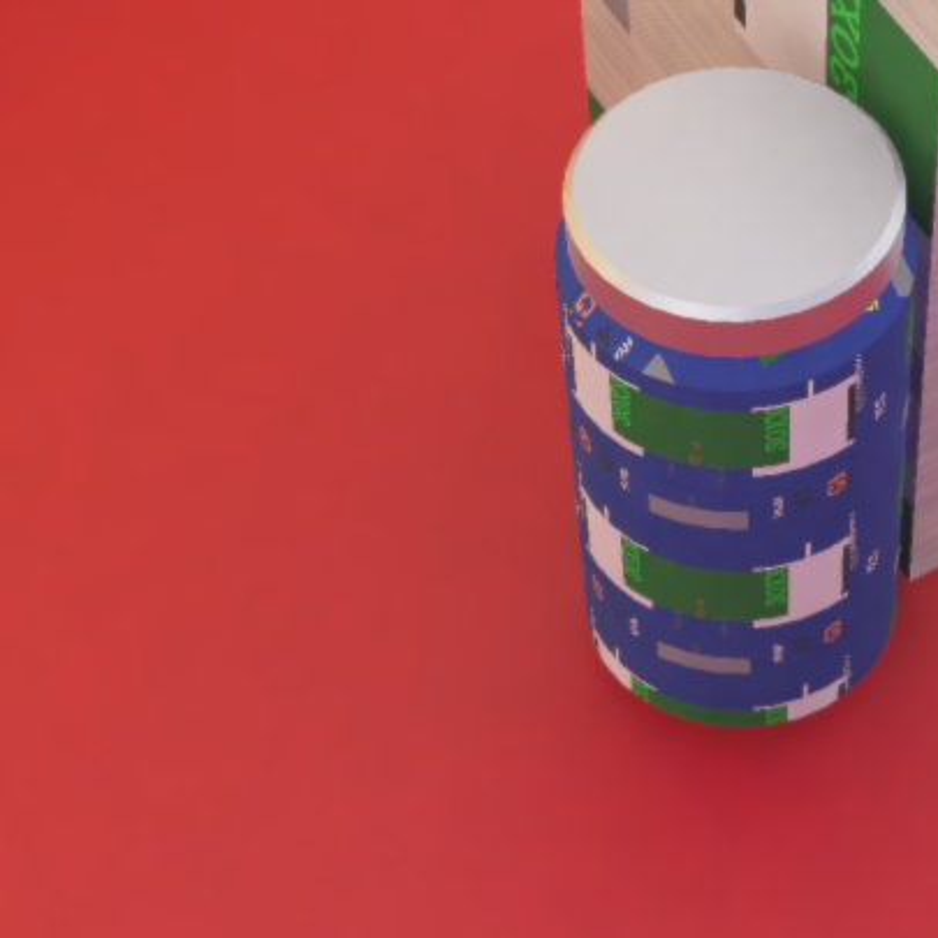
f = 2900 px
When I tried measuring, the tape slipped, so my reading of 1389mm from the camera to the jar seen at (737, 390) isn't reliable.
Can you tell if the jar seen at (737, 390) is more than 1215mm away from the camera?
Nope

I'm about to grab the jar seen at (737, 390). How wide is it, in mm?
About 73mm.

